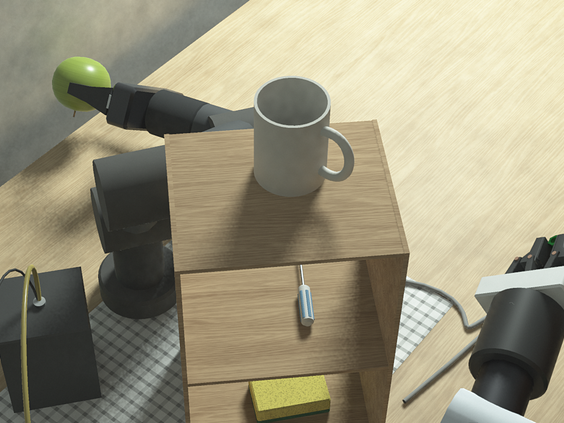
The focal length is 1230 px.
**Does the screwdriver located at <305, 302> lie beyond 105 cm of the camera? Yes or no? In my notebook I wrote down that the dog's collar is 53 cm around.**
Yes.

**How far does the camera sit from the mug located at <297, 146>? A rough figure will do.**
Approximately 117 cm.

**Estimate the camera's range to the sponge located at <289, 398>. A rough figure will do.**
Approximately 147 cm.

